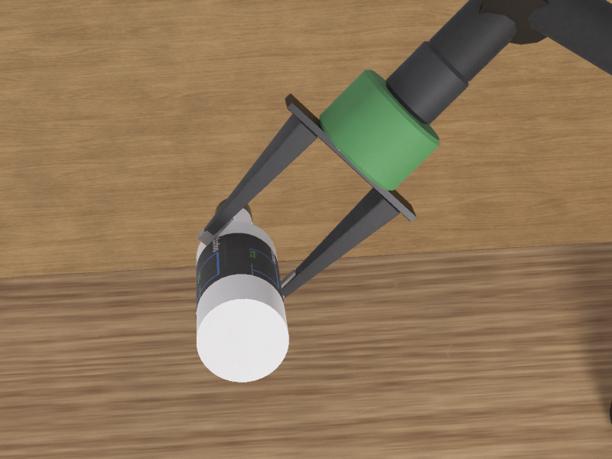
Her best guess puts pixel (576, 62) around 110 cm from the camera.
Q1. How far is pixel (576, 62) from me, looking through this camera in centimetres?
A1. 198 cm.

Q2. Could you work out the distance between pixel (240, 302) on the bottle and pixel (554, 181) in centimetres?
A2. Close to 112 cm.

